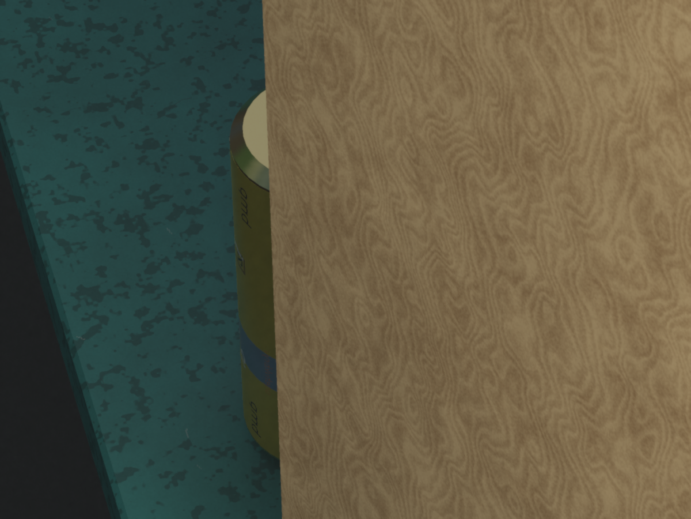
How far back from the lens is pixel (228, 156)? Its depth is about 1.081 m.
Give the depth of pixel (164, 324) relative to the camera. About 1.027 m from the camera.
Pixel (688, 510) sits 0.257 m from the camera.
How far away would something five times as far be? Going by the figure you gave, it's 1.285 m.
